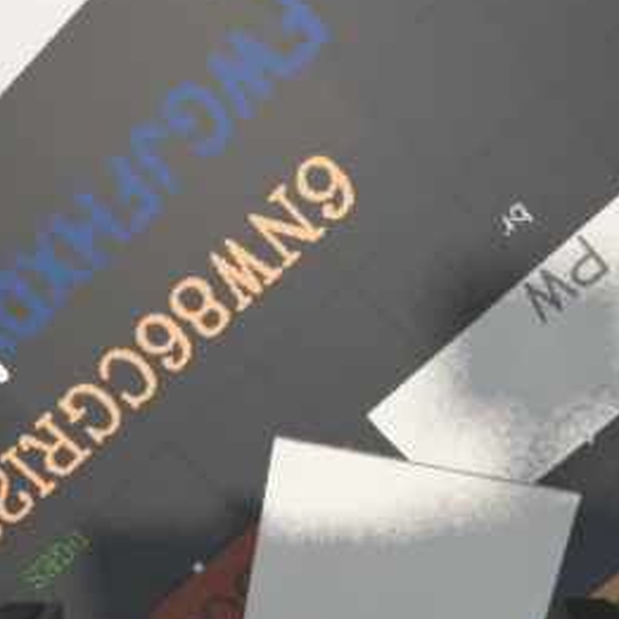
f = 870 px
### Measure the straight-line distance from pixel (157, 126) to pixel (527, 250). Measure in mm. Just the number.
81

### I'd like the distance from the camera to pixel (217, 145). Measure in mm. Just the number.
187

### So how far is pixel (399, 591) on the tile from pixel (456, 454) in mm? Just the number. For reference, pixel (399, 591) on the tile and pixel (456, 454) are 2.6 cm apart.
26

